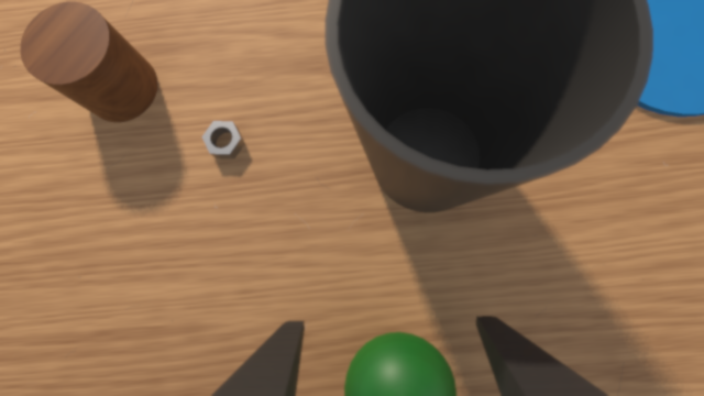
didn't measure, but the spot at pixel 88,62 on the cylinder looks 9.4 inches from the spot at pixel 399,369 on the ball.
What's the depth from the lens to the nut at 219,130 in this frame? about 8.3 inches
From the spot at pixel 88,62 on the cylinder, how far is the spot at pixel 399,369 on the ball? about 6.7 inches
